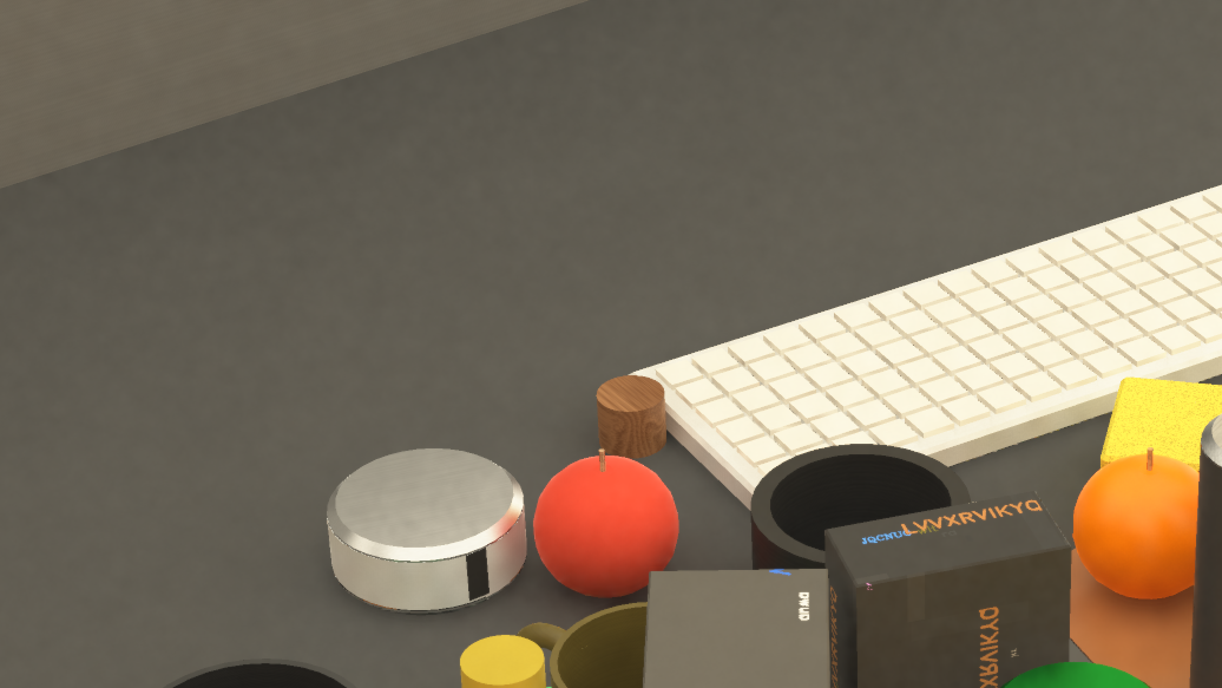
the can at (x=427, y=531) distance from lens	164 cm
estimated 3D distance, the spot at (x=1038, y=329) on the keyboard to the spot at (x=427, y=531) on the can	33 cm
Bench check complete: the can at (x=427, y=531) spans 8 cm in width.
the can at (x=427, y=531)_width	8 cm
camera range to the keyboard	172 cm
